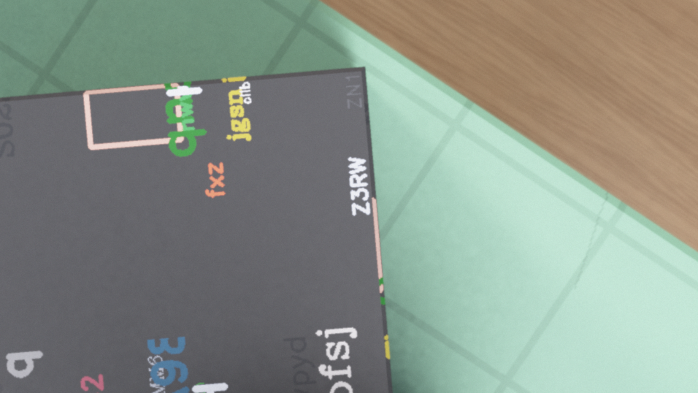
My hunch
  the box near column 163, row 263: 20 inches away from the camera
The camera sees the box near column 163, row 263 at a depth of 14.6 inches.
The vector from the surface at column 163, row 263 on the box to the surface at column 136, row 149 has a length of 0.8 inches.
